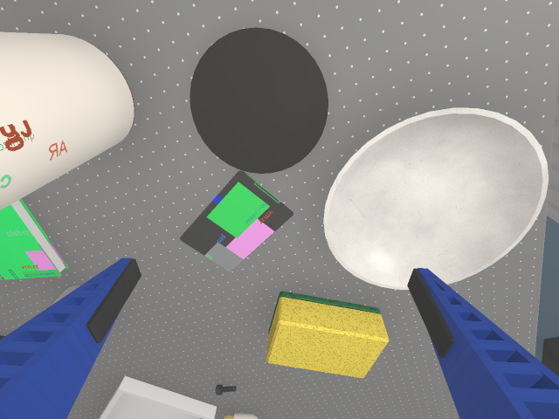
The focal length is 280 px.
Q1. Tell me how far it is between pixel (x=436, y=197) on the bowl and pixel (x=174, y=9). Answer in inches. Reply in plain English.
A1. A straight line from pixel (x=436, y=197) on the bowl to pixel (x=174, y=9) would be 8 inches long.

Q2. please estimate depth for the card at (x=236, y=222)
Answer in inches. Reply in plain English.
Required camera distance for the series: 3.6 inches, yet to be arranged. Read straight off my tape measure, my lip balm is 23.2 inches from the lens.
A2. The distance between the lens and the card at (x=236, y=222) is 8.7 inches.

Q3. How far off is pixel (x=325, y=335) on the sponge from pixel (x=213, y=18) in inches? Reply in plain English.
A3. Measured point to point, pixel (x=325, y=335) on the sponge and pixel (x=213, y=18) are 9.5 inches apart.

